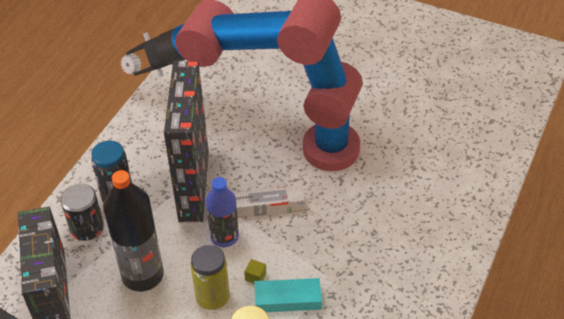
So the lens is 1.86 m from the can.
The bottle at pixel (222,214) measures 0.06 m across.
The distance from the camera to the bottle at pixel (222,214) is 1.83 m.
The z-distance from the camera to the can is 1.86 m.
